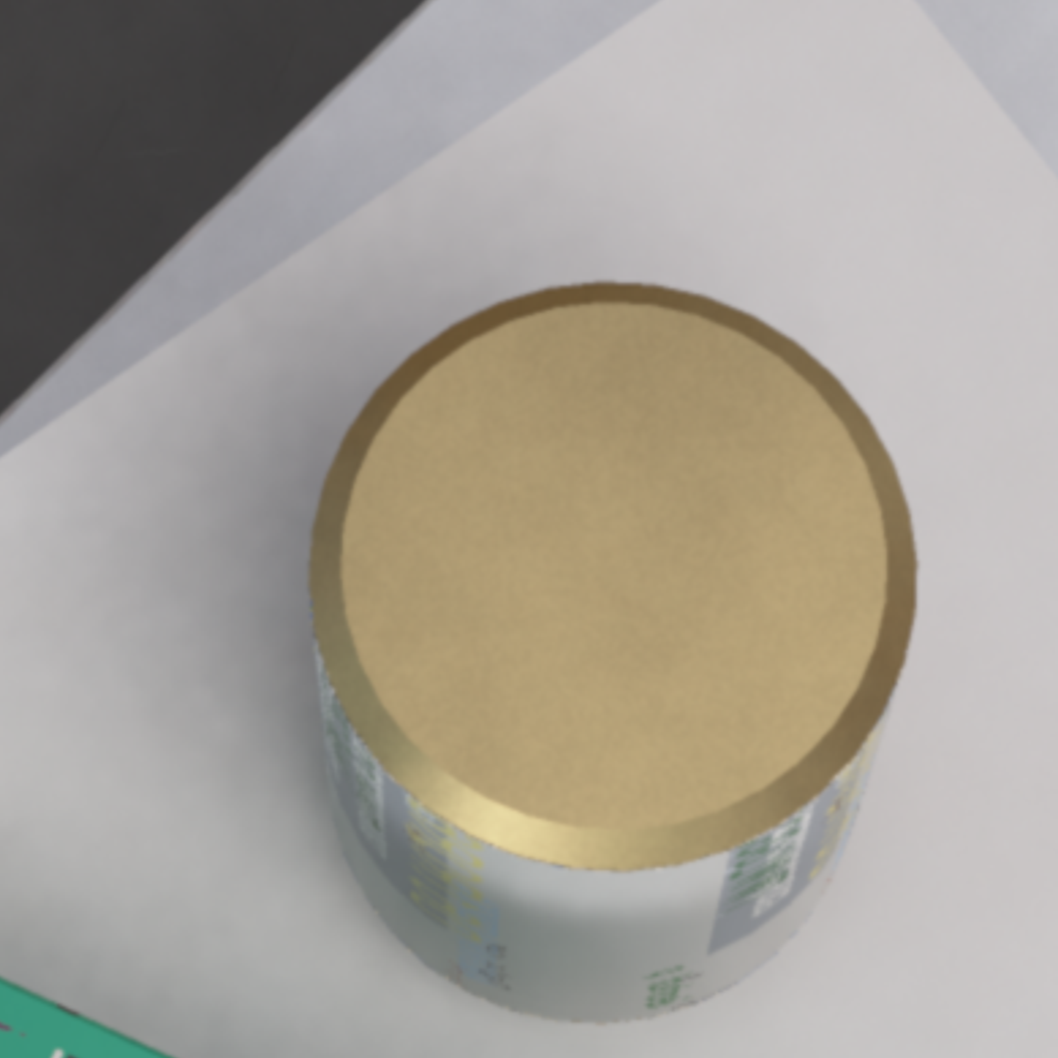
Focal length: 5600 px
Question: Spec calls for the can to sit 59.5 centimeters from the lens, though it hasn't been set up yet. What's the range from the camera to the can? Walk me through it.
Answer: Real size ≈ 7.2 cm
Opposite edges: (320, 679), (913, 622)
Size in the image = √((913 - 320)² + (679 - 622)²) = 596 px
Distance from the camera = focal length × real size / size in the image = 5600 × 7.2 / 596 = 67.7 cm
